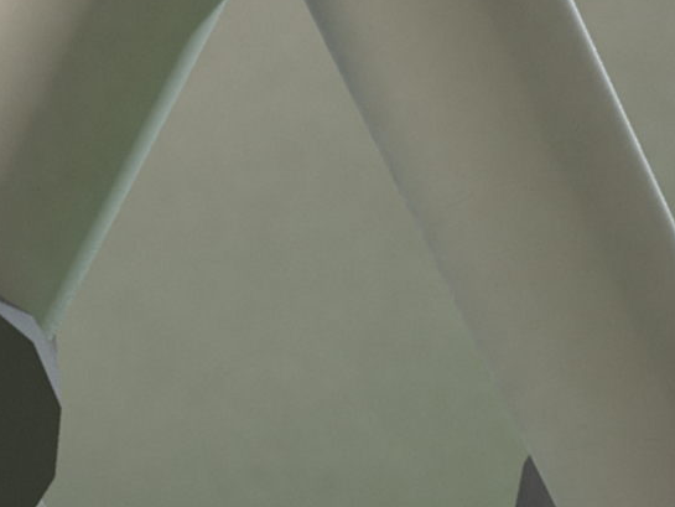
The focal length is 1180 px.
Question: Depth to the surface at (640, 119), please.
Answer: 55.6 cm.

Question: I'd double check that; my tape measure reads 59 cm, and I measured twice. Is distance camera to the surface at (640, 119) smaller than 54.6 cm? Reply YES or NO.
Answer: NO.

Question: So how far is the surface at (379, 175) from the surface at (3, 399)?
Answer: 40.9 cm.

